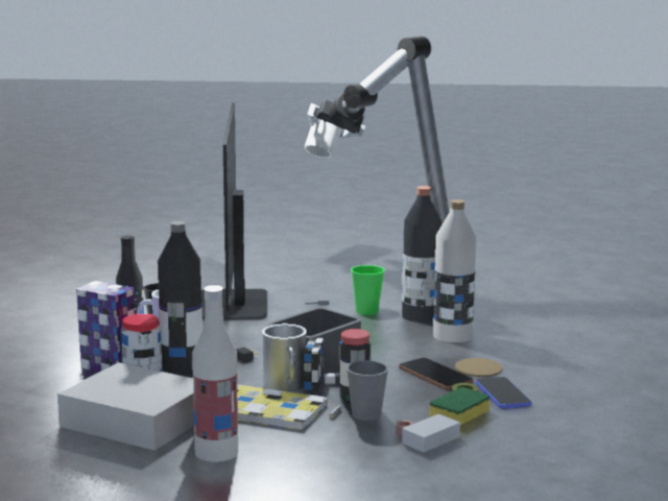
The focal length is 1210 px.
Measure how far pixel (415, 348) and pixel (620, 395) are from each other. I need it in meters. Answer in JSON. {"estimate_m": 0.47}
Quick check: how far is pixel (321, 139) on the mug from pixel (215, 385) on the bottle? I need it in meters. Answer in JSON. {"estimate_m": 1.18}
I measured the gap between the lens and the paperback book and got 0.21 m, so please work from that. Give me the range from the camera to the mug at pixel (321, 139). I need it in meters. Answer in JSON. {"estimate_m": 3.09}
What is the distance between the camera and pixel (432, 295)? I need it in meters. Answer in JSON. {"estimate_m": 2.79}
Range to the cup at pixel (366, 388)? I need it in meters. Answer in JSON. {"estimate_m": 2.23}
